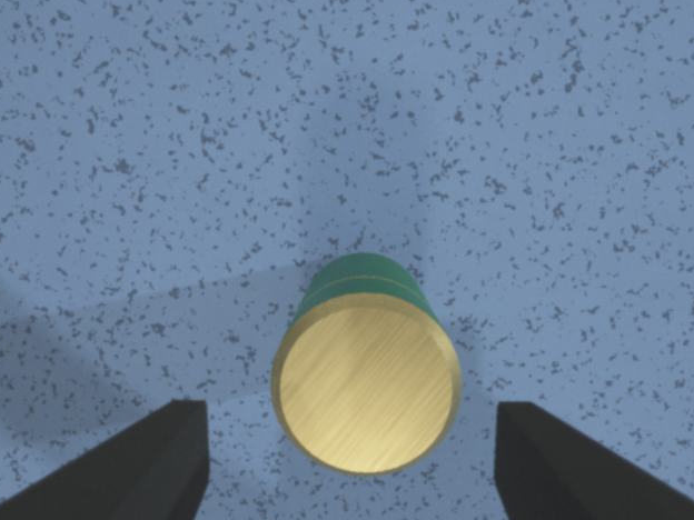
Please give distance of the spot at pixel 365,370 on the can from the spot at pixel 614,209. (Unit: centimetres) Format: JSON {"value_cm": 18.8}
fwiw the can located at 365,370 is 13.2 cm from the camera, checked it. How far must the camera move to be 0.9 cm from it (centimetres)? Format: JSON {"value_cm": 12.3}
